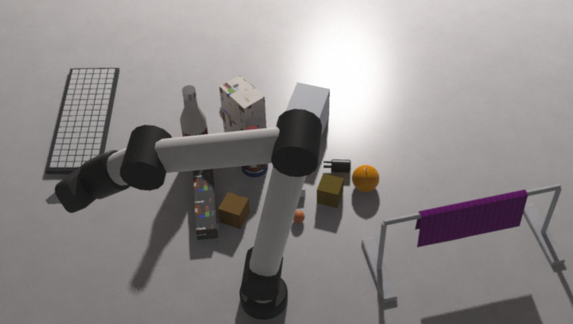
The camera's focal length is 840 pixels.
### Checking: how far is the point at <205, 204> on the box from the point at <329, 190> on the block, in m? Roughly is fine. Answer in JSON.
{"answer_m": 0.3}

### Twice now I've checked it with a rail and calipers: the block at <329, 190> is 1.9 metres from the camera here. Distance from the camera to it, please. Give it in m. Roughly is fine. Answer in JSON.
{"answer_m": 1.9}

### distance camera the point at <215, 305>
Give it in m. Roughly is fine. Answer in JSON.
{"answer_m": 1.8}

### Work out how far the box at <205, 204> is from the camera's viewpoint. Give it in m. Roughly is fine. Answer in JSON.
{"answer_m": 1.9}

